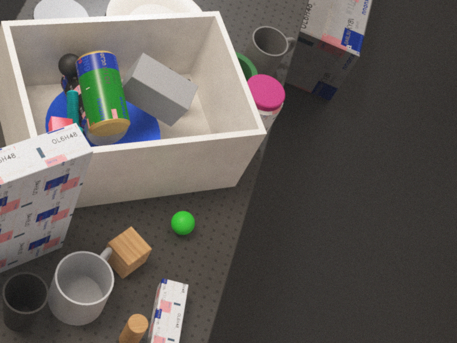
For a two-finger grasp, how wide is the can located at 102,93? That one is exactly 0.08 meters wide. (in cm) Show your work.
Physical size = 8.0 cm (from the question)
No estimate is needed, so the answer is 8.0 cm.
